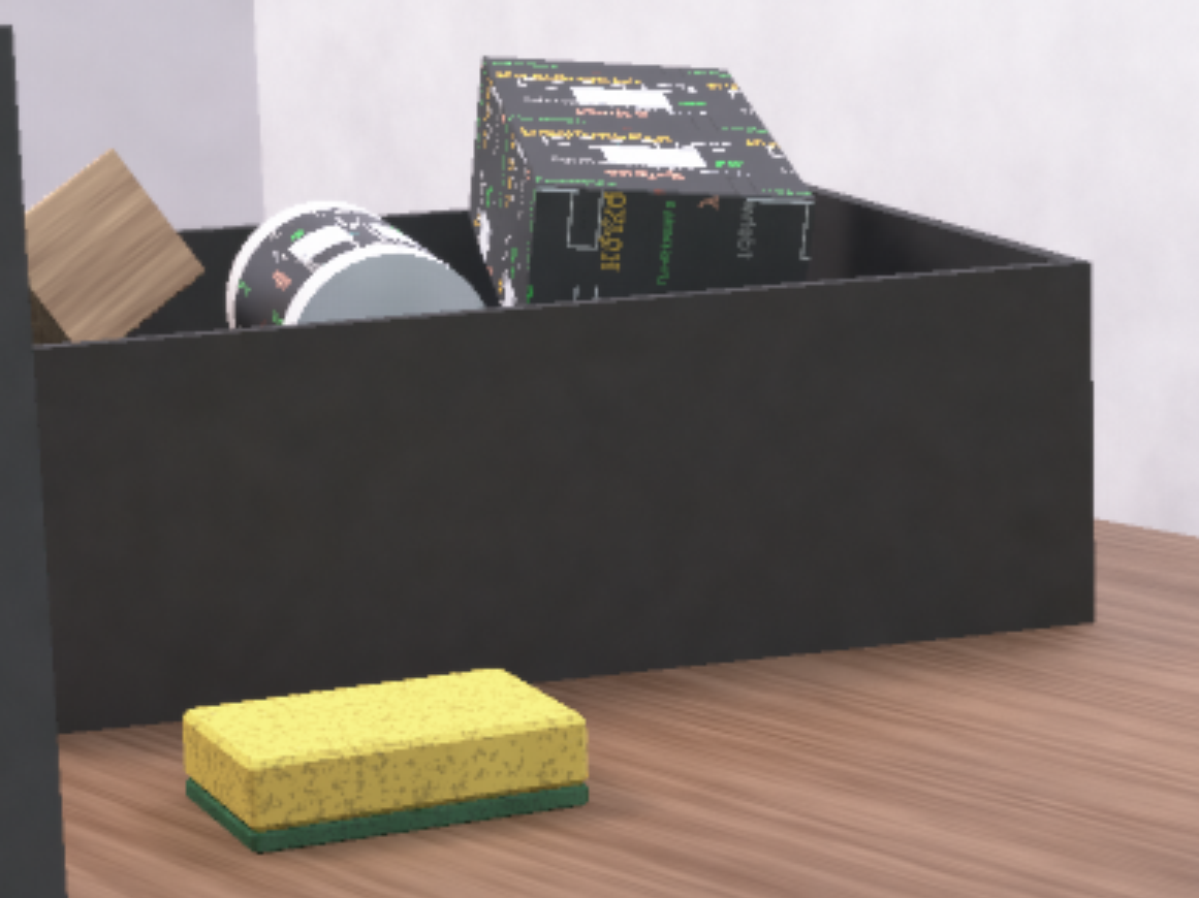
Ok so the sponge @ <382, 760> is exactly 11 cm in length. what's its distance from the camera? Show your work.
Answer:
Real span = 11.0 cm, as given
Endpoints: (186, 786), (582, 733)
Apparent span = sqrt((582 - 186)^2 + (786 - 733)^2) = 400 px
Focal length: about 3590 px
Distance = focal length * real span / apparent span = 3590 * 11.0 / 400 = 98.7 cm
